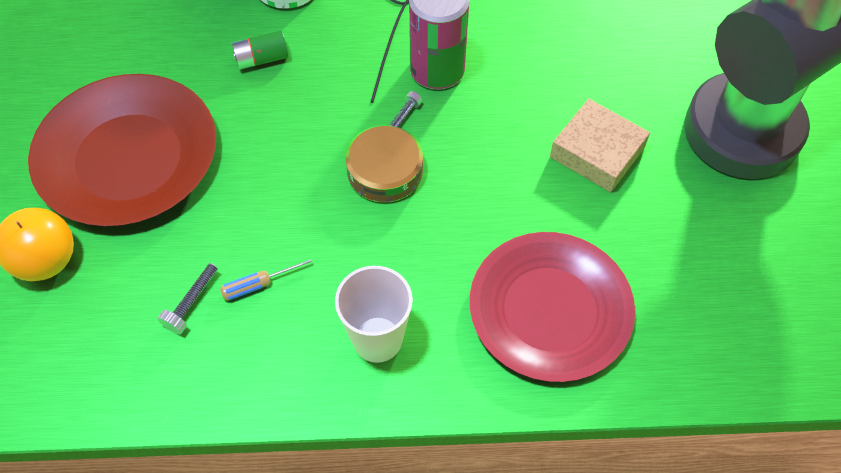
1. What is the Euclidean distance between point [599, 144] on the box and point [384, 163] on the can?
about 23.9 cm
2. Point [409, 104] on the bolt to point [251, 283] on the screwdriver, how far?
about 28.5 cm
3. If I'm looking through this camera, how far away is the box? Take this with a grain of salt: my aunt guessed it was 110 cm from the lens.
about 100.6 cm
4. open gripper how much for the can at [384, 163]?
about 8.3 cm
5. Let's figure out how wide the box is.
about 8.5 cm
